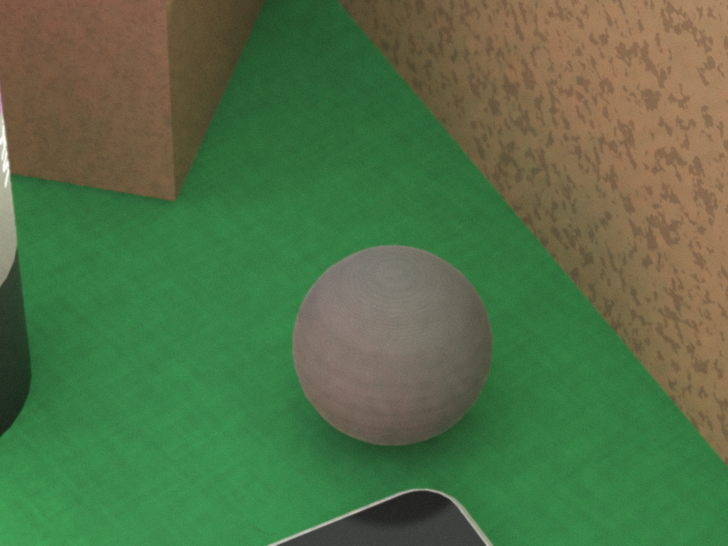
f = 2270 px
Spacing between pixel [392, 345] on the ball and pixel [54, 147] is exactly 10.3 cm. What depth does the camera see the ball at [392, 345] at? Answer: 38.7 cm from the camera.
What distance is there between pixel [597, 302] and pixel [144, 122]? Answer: 9.5 cm
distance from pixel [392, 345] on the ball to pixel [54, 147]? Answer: According to the information above, 10.3 cm.
